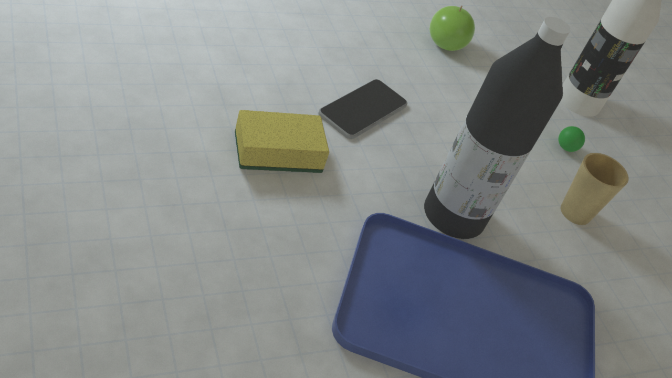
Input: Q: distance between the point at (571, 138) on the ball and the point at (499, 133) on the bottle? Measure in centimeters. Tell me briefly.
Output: About 33.7 cm apart.
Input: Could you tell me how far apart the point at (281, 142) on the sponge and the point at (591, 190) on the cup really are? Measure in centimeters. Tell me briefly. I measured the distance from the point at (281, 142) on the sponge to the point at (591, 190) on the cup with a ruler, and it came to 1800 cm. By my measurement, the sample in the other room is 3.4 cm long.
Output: 1800 cm can't be right. It looks like about 42.3 cm.
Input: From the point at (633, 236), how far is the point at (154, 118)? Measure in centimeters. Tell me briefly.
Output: About 69.1 cm.
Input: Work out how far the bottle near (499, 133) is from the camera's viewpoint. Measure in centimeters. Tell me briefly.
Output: 89.2 cm or so.
